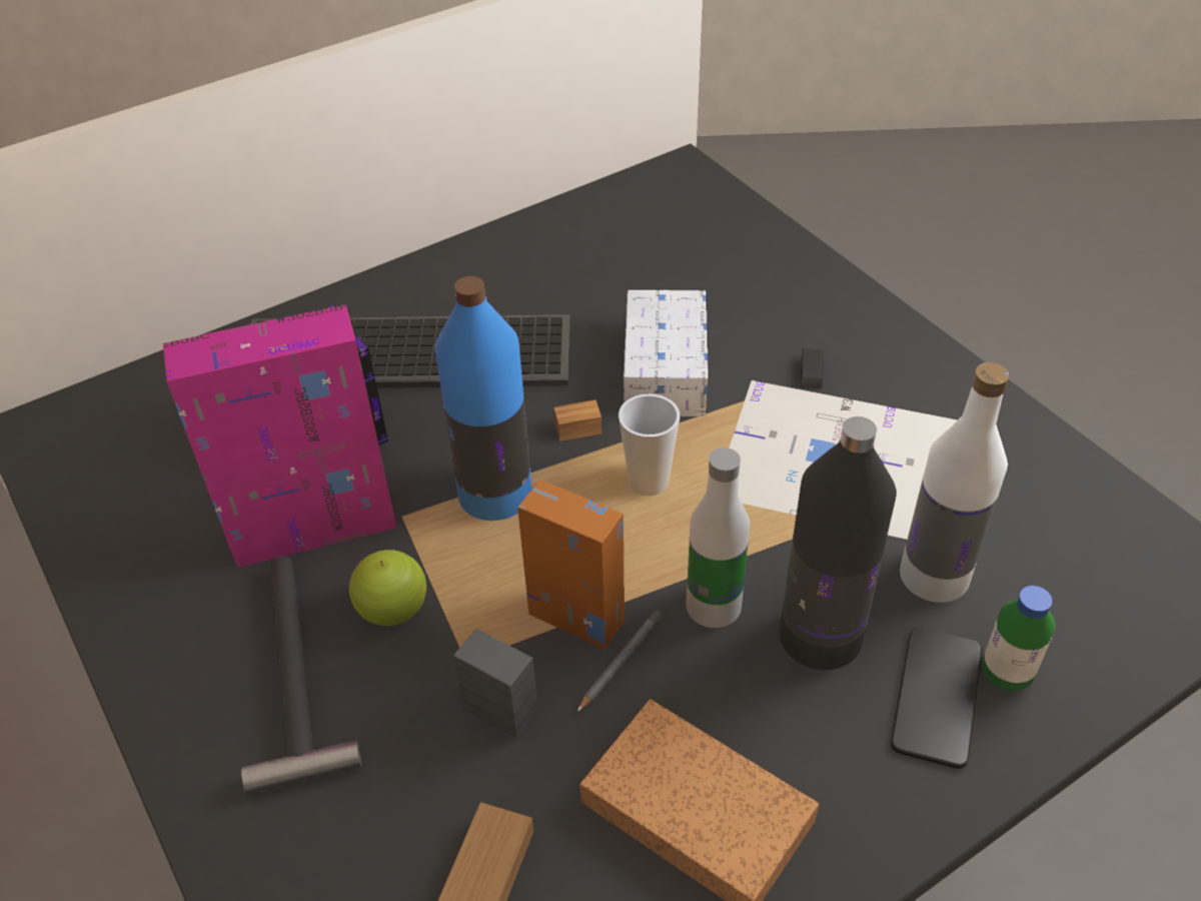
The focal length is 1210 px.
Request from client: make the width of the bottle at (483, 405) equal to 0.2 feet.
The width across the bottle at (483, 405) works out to 0.3 feet.
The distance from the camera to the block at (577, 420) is 4.8 feet.
